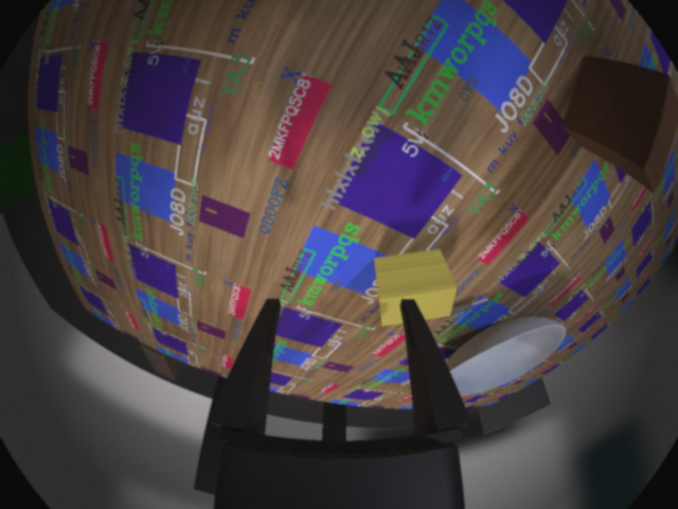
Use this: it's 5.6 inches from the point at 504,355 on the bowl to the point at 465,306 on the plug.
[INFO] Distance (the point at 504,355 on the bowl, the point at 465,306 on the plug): 5.6 inches
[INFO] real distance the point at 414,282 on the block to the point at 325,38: 4.6 inches
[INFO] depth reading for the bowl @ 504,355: 8.5 inches
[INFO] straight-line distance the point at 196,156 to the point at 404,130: 3.8 inches
